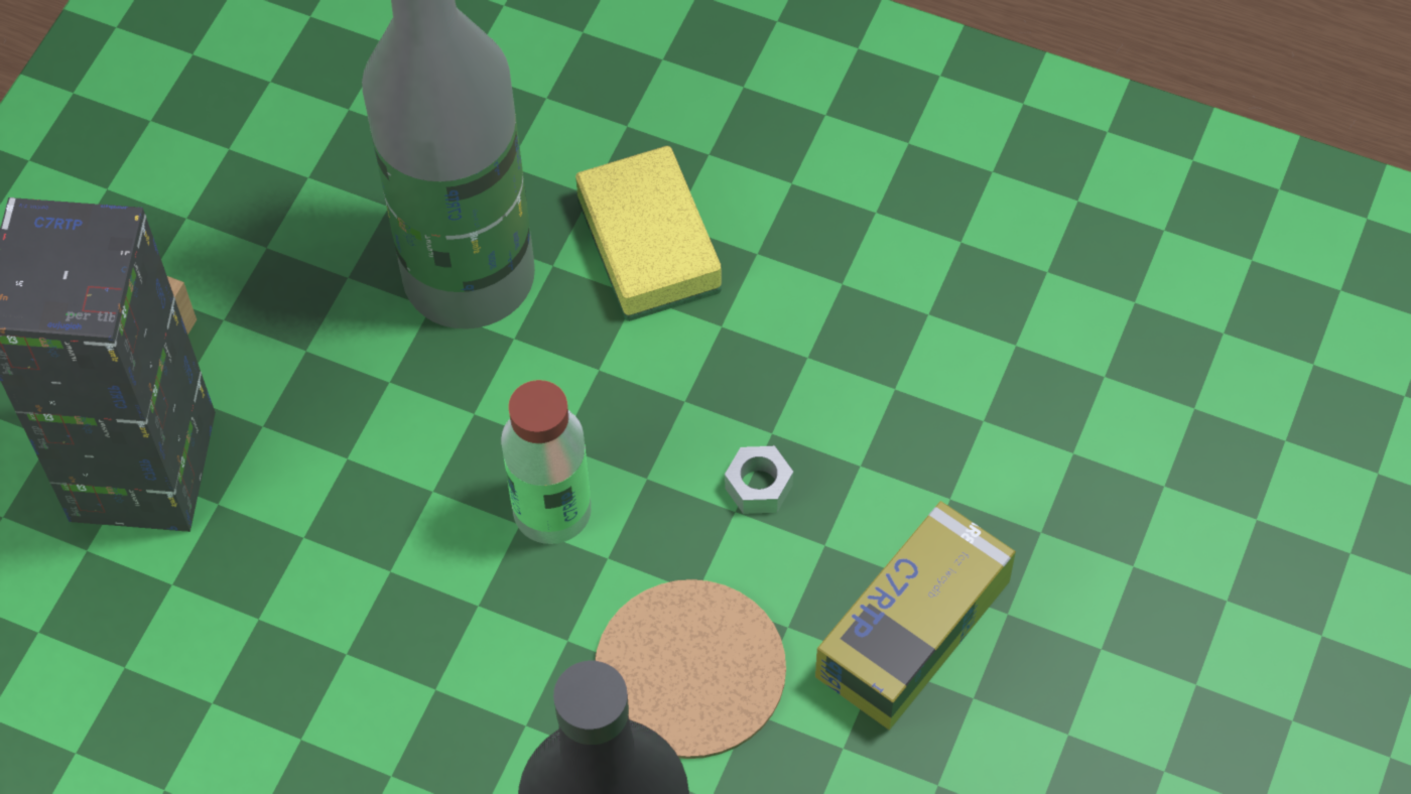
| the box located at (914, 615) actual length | 0.11 metres. |
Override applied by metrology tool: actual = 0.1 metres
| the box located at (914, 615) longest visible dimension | 0.1 metres. |
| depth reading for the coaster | 1.25 metres. |
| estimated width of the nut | 0.03 metres. |
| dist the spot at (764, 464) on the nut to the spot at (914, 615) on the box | 0.12 metres. |
